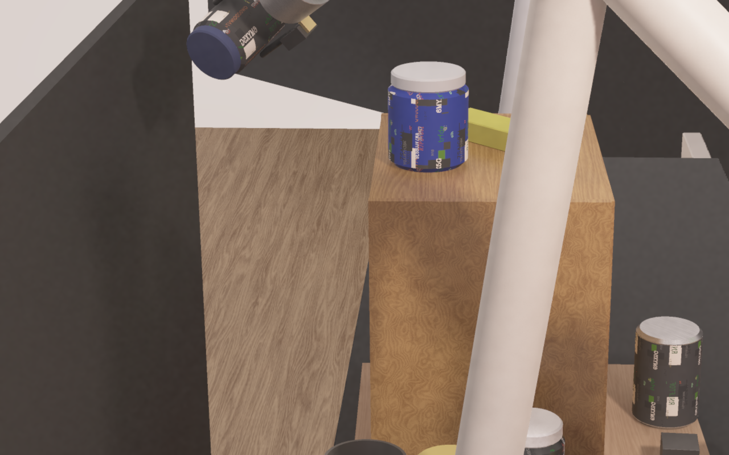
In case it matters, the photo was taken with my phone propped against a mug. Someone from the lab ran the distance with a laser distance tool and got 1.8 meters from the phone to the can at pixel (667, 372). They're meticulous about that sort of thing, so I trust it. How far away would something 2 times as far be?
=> 3.6 meters.
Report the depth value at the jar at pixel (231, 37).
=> 2.06 meters.
